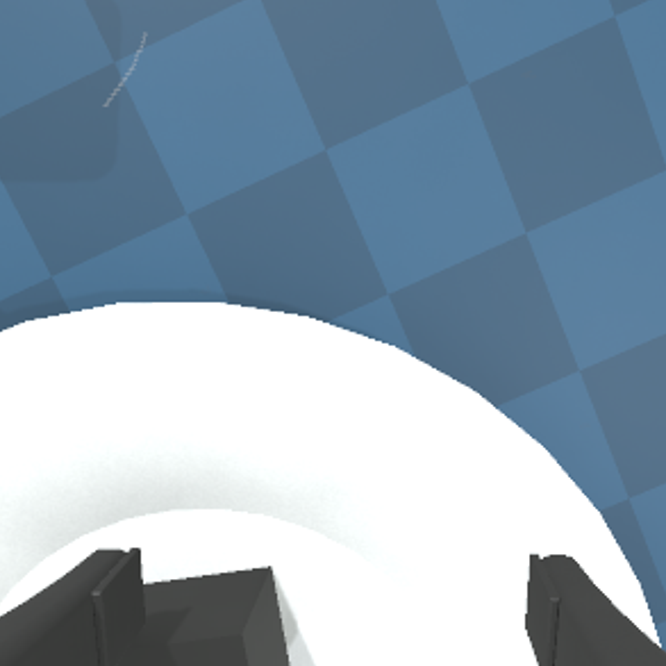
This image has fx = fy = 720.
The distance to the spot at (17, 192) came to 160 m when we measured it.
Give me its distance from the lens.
I think there's been a mix-up: it looks like 159 millimeters, not 160 m.
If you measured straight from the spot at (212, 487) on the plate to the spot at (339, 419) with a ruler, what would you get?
32 millimeters
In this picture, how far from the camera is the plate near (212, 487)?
153 millimeters
